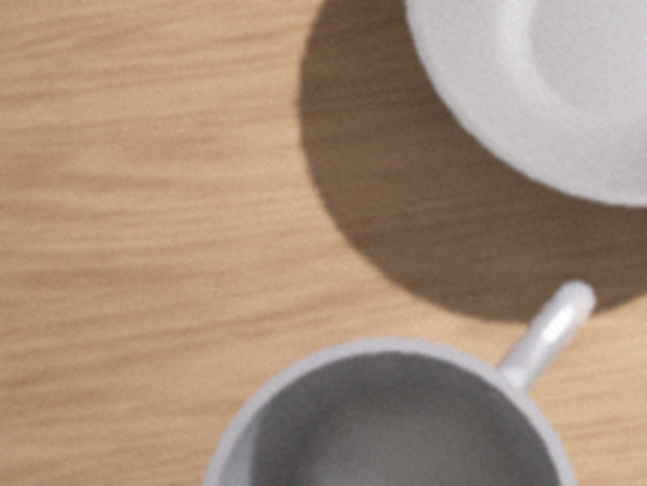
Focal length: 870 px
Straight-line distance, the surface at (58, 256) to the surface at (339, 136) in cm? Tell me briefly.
The distance is about 10.5 cm.
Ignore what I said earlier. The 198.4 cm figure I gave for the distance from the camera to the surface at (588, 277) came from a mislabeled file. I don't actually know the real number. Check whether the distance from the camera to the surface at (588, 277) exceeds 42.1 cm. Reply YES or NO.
NO
